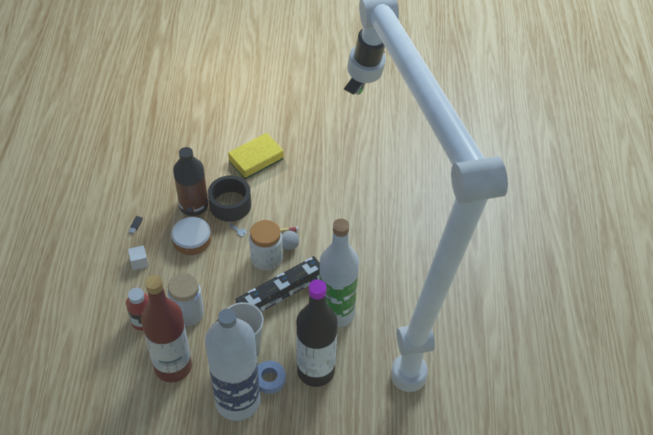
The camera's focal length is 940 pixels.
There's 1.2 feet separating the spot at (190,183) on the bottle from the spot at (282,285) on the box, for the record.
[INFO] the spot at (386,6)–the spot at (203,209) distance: 2.8 feet
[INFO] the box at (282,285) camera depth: 7.8 feet
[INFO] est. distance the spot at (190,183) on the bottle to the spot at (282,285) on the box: 1.2 feet
